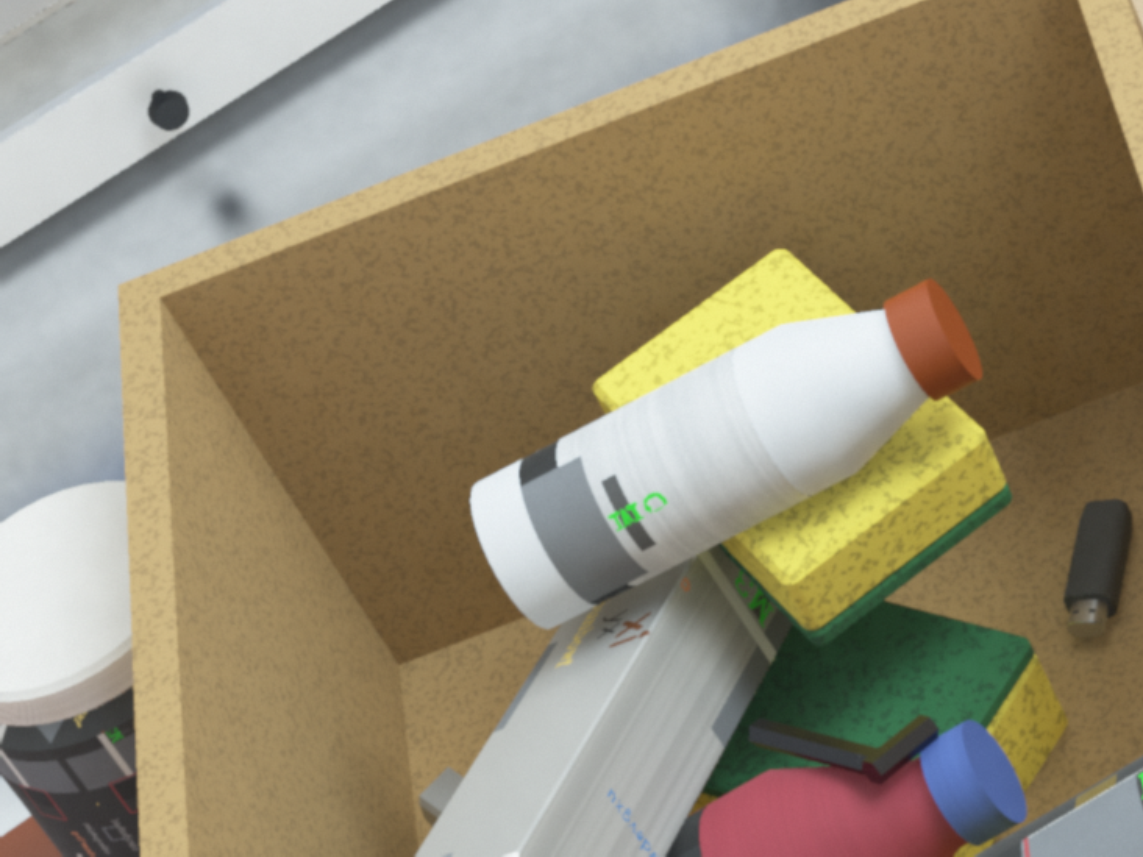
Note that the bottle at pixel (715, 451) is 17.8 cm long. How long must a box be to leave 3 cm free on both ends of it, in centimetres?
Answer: 23.8
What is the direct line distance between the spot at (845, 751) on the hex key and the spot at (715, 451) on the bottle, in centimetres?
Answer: 10.8
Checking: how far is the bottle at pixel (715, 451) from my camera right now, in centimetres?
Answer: 139.4
